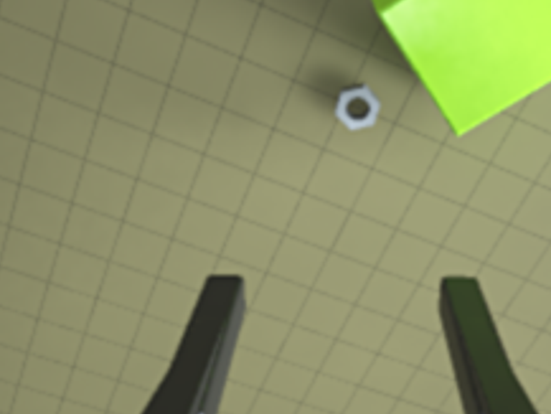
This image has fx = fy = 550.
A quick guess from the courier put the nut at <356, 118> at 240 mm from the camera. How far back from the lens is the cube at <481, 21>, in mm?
Around 155 mm
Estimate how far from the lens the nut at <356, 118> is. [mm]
Around 221 mm
